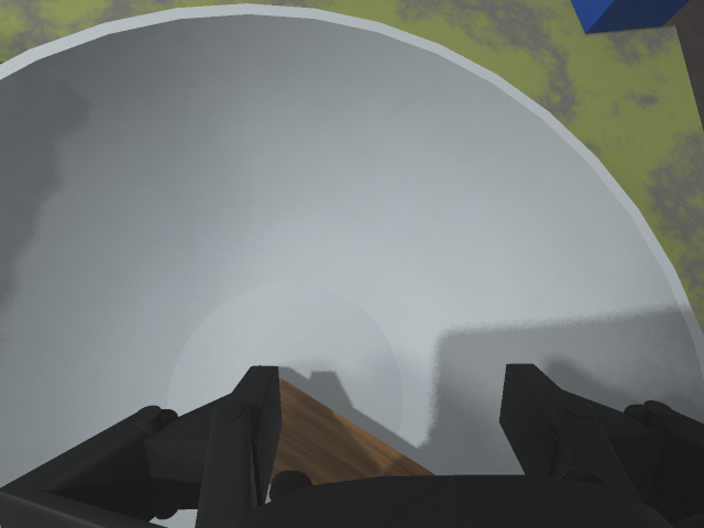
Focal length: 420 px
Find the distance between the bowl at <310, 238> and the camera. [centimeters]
13.9cm.

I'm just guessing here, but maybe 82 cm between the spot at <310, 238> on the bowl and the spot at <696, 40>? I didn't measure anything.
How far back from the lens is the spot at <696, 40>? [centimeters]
That's 107.9cm.

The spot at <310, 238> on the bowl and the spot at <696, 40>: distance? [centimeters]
Estimated: 141.9cm.

